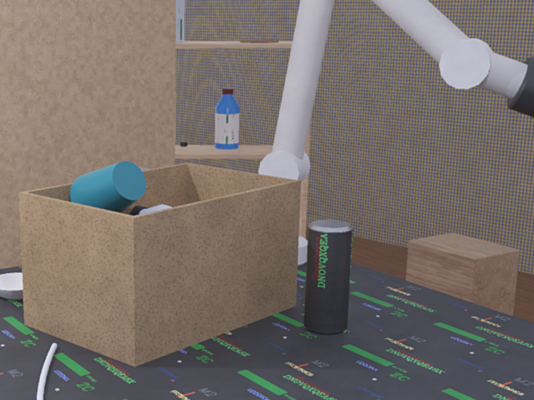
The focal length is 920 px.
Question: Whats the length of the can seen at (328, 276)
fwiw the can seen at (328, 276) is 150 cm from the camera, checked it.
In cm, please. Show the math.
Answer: Distance = 150.0 cm (your figure)
Edge pixels: (325, 334), (331, 220)
Size in the image = sqrt((331 - 325)^2 + (334 - 220)^2) = 114 px
Actual size = distance * size in the image / focal length = 150.0 * 114 / 920 = 18.6 cm
